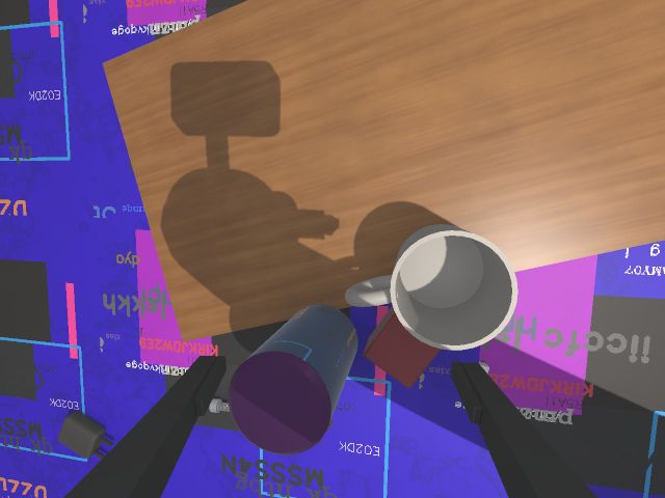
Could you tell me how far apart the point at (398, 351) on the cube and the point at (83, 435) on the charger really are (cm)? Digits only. 35
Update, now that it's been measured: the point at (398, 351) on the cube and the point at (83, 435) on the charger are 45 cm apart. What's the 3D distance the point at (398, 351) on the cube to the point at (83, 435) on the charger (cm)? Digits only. 45
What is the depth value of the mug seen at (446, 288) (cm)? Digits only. 40
